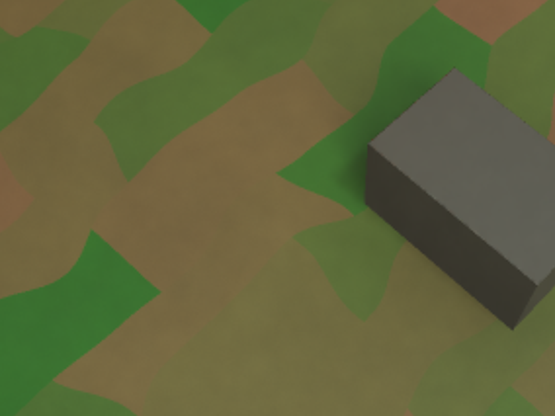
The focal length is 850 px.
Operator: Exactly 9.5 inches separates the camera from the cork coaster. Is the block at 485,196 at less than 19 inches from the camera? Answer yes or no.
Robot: Yes
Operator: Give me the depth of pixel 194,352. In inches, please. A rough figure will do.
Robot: Approximately 15 inches
